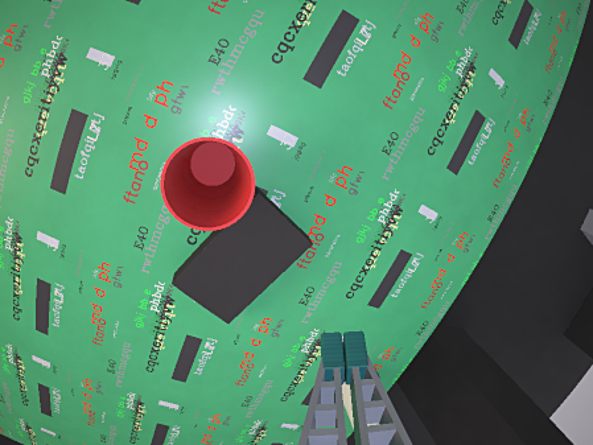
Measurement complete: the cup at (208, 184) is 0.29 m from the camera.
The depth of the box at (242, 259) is 0.301 m.
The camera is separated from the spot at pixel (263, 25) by 0.252 m.
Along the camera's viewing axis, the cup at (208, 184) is 0.29 m out.
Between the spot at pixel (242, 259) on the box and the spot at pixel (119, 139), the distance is 0.159 m.
